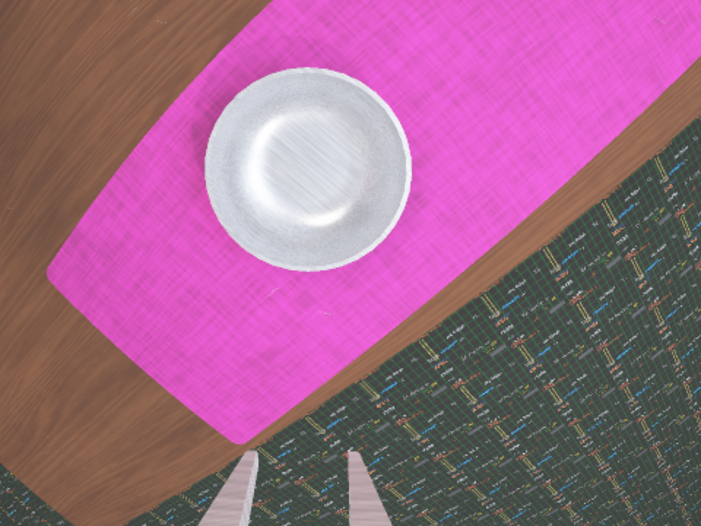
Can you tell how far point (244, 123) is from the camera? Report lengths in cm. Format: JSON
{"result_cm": 27.8}
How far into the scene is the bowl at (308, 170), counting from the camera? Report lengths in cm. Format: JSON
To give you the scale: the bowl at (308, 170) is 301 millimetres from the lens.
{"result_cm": 30.1}
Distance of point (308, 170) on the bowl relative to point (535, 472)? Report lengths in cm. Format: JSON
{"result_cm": 133.9}
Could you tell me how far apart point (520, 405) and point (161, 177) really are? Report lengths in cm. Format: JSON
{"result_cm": 114.1}
